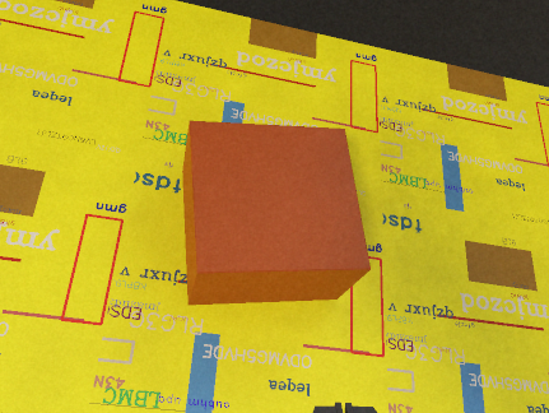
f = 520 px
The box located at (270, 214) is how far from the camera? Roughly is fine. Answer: about 34 centimetres
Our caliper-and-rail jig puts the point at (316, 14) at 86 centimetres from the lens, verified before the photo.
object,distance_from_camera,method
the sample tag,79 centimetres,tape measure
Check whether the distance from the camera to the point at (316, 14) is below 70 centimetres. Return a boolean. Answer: false
